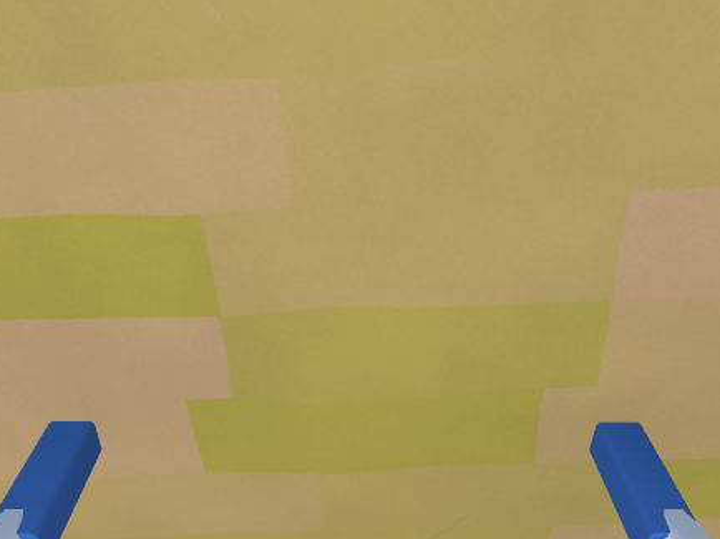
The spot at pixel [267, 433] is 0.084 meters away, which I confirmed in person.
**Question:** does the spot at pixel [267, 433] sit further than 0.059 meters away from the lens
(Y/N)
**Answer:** Y

